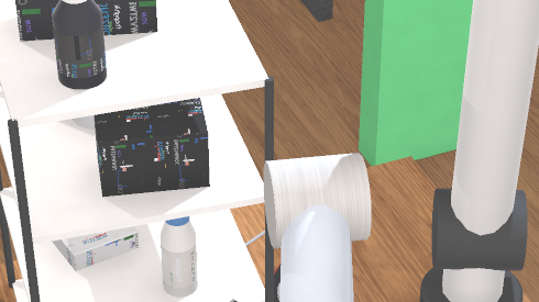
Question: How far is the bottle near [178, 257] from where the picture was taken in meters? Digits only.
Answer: 1.9

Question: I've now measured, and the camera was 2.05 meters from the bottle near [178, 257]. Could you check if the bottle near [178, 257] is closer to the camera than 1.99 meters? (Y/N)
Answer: N

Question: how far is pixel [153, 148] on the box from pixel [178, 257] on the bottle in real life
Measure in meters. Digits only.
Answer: 0.17

